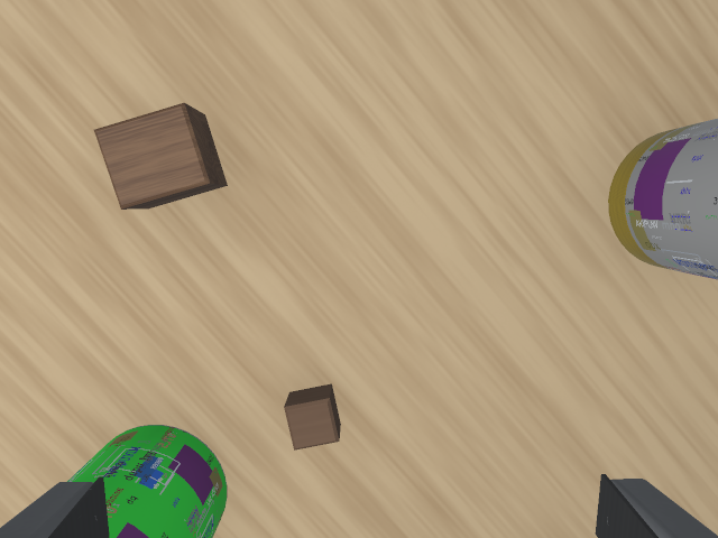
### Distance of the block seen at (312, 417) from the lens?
22.4cm

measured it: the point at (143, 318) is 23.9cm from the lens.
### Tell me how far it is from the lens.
23.9cm

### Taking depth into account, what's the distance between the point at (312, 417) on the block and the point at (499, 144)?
14.7cm

